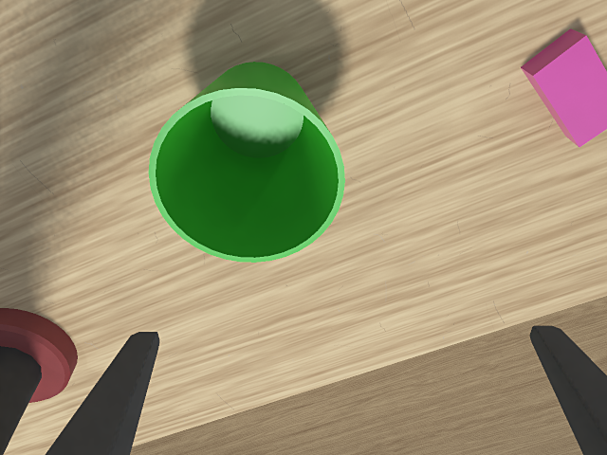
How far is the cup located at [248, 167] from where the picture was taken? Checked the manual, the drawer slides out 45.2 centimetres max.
30.2 centimetres

